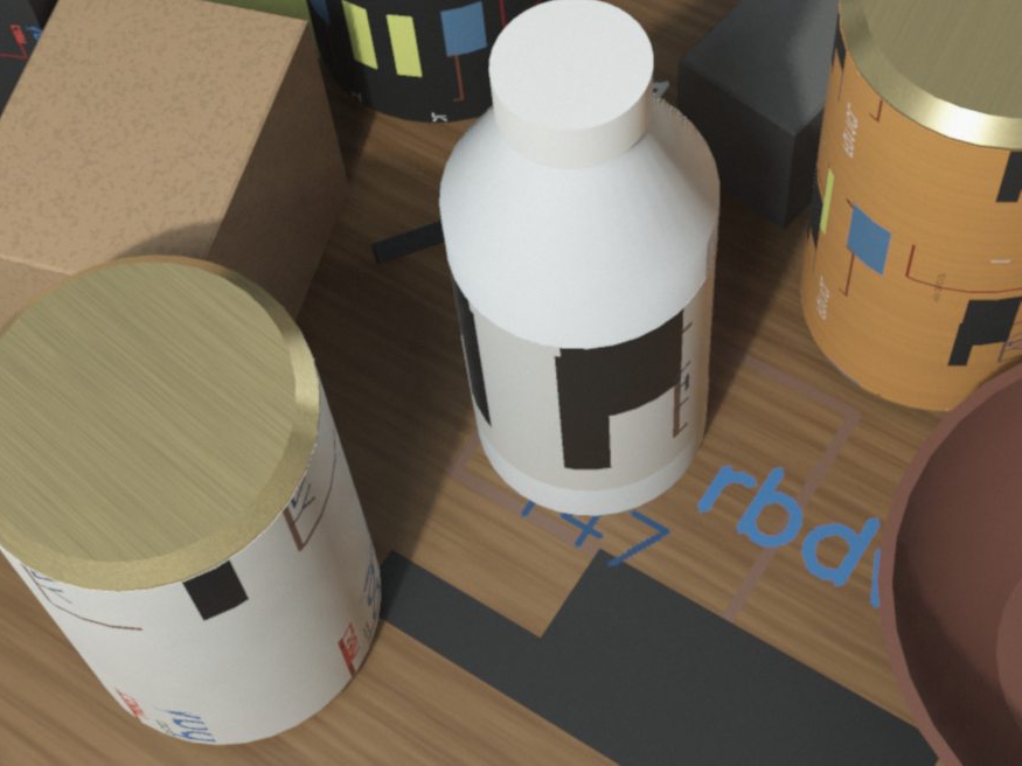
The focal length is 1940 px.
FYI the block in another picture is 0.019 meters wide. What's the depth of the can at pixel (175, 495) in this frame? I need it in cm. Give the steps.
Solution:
Real size ≈ 7.1 cm
Opposite edges: (44, 605), (322, 392)
Apparent size = √((322 - 44)² + (605 - 392)²) = 350 px
Distance = focal length · real size / apparent size = 1940 · 7.1 / 350 = 39.4 cm
